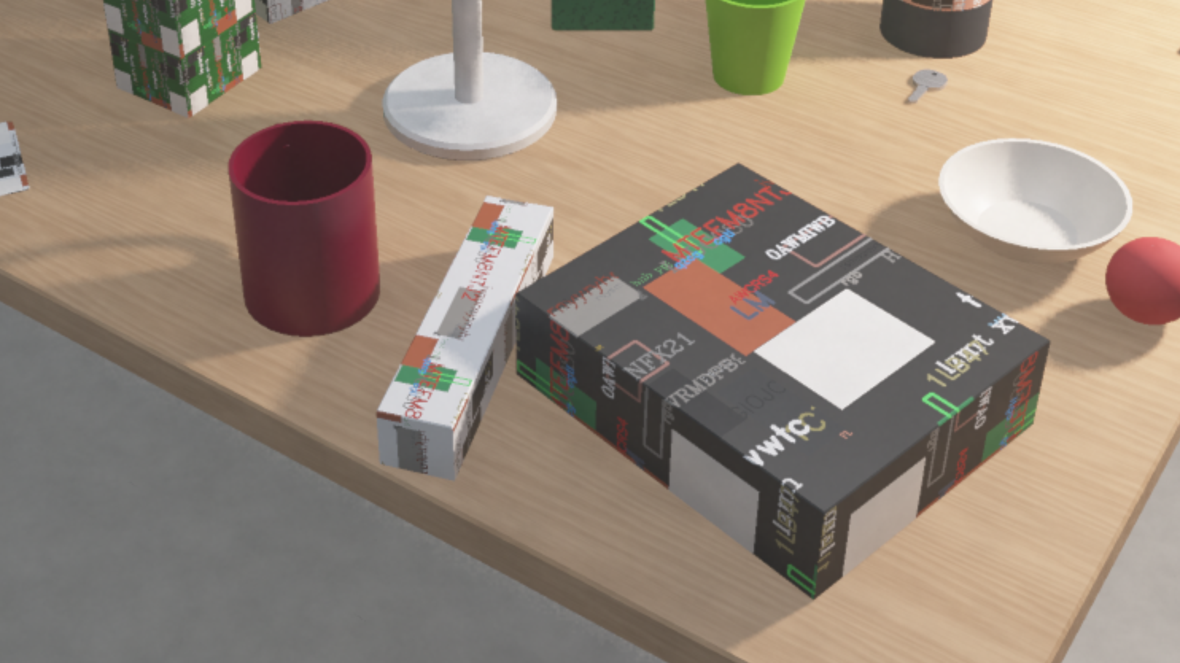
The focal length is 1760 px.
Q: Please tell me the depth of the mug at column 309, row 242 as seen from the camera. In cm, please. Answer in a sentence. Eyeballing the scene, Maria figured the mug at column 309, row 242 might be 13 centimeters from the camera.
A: I'd estimate 99.6 centimeters.
